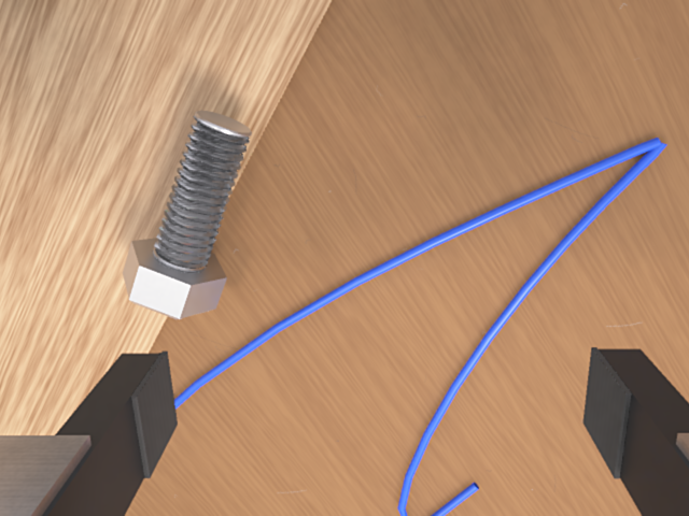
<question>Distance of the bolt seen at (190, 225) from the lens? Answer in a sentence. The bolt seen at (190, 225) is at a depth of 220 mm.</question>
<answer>You said it's 220 mm.</answer>
